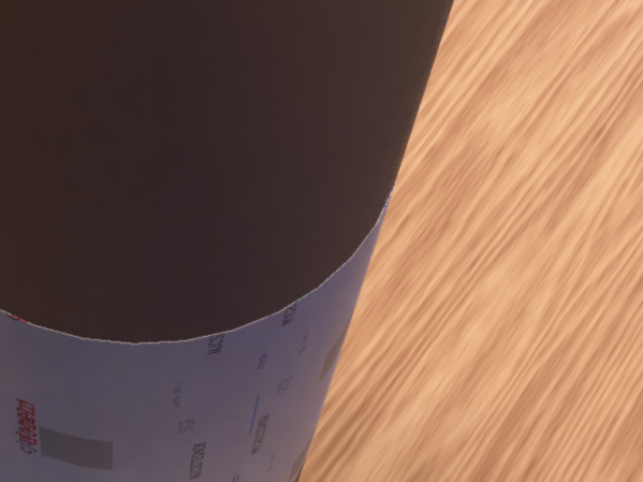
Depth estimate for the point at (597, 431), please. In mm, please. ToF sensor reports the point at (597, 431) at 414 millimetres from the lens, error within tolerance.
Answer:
414 millimetres
